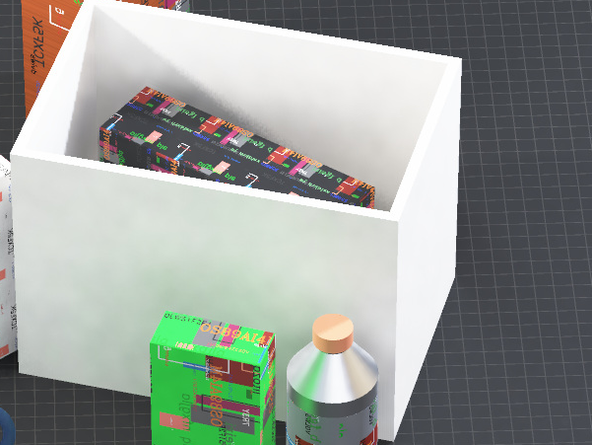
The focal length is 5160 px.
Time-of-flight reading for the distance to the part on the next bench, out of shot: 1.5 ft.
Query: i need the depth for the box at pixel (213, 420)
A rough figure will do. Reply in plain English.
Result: 12 ft from the camera.
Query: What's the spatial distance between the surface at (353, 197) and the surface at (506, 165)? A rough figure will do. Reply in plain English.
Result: ~1 ft
